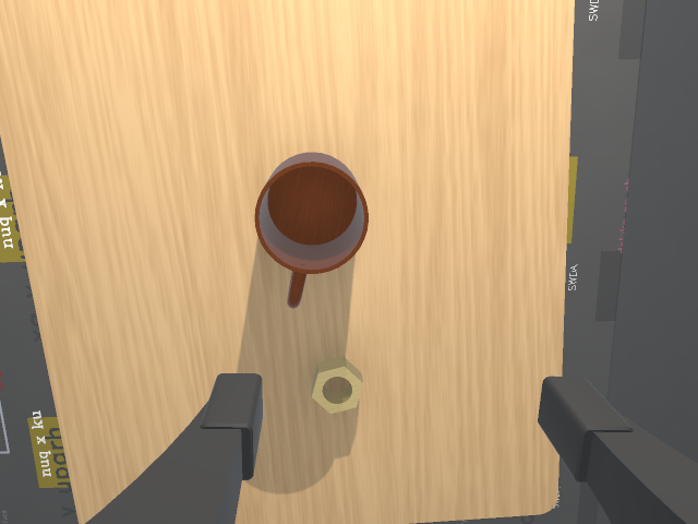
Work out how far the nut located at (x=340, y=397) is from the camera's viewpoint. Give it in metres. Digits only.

0.513

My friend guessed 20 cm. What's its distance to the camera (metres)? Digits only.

0.513

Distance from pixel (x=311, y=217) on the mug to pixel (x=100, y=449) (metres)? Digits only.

0.278

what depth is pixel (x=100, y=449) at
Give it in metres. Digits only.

0.526

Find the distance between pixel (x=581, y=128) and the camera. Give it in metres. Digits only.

0.477

